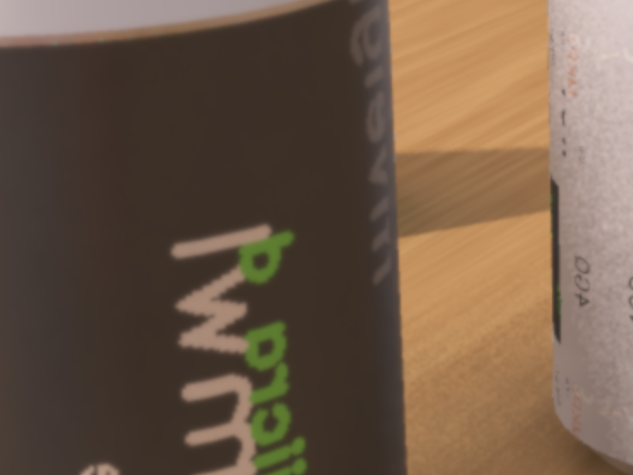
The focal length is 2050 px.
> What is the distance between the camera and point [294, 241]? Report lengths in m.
0.23
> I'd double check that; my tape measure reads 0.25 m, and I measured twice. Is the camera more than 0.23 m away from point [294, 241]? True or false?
true
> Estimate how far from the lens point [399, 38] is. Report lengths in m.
0.71
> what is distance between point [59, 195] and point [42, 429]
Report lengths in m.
0.03
